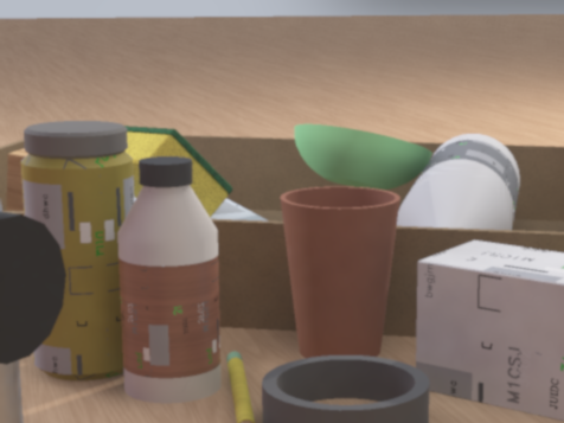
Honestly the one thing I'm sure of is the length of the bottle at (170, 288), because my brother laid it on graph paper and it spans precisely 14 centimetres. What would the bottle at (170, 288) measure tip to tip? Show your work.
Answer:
Physical size = 14.0 cm (as stated)
No estimate is needed, so the answer is 14.0 cm.
